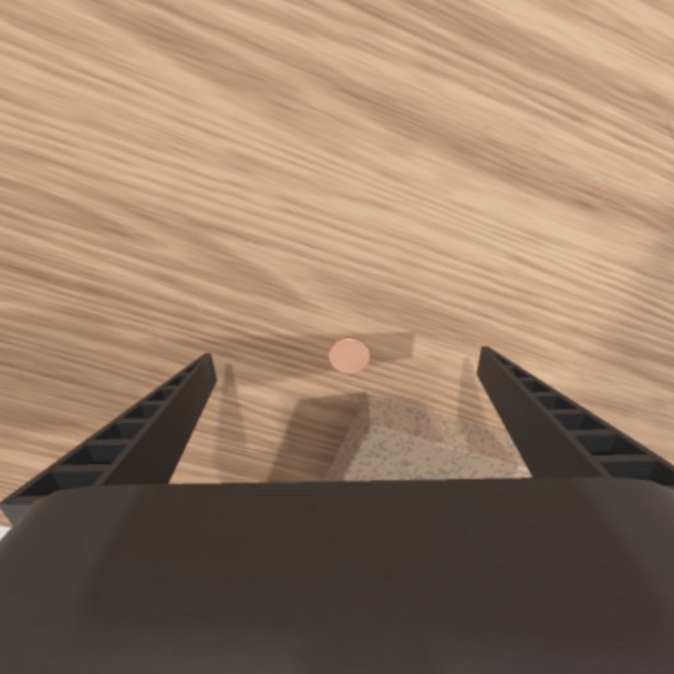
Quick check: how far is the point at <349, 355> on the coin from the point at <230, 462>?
around 101 mm

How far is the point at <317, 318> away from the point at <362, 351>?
around 26 mm

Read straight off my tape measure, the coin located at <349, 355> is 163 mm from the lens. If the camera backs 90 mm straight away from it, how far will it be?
253 mm

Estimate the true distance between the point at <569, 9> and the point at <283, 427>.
around 202 mm

